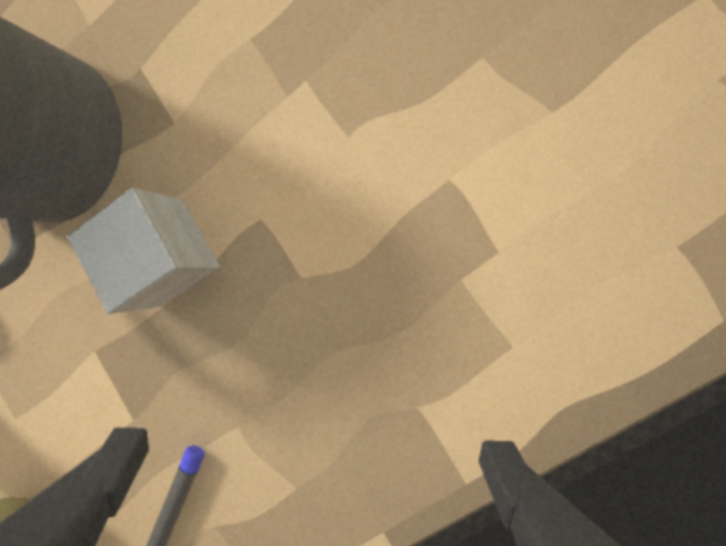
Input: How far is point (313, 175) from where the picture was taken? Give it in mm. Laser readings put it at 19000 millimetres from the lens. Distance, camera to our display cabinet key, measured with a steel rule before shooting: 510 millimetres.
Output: It looks closer to 216 millimetres, so I'd double-check that 19000 millimetres.
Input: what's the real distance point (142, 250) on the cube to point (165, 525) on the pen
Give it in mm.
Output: 136 millimetres
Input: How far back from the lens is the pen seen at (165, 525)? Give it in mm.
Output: 224 millimetres
